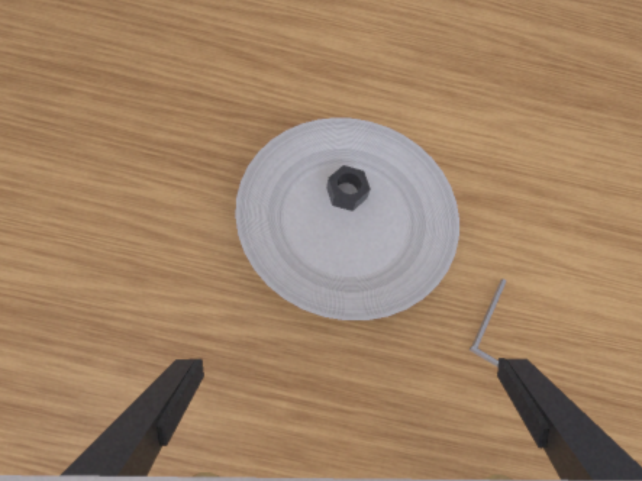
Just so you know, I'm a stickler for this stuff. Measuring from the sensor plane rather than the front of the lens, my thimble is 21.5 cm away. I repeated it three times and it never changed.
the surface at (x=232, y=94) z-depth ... 42.3 cm
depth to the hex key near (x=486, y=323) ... 35.1 cm
